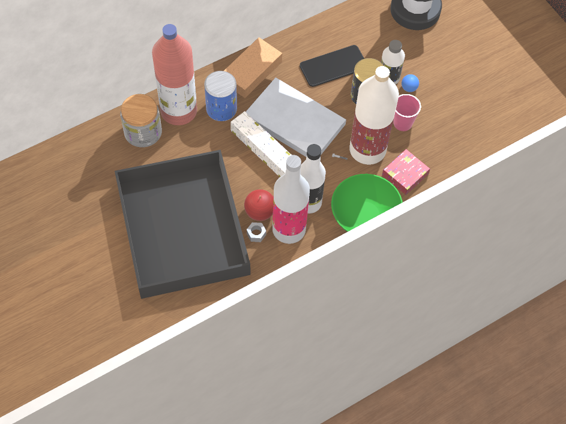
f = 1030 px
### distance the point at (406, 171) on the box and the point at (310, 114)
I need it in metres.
0.27

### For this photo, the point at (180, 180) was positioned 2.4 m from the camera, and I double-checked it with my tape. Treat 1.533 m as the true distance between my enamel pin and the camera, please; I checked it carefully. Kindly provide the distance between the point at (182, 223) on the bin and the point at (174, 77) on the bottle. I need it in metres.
0.33

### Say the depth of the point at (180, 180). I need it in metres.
2.4

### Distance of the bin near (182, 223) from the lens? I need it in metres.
2.35

